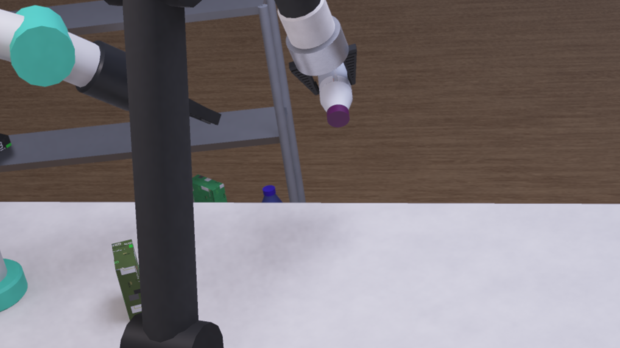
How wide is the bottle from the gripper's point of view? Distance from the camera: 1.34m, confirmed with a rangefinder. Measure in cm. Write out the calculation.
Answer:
Depth = 134.0 cm (your figure)
Edge pixels: (319, 97), (351, 93)
Apparent size = sqrt((351 - 319)^2 + (97 - 93)^2) = 32 px
Focal length: about 1000 px
True size = depth * apparent size / focal length = 134.0 * 32 / 1000 = 4.3 cm
